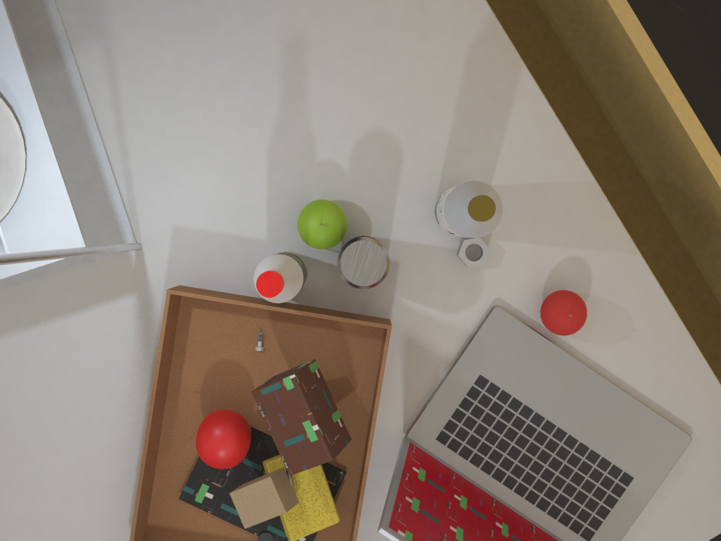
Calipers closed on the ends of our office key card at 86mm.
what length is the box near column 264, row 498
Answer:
It measures roughly 79mm.
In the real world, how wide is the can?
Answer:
65mm, roughly.
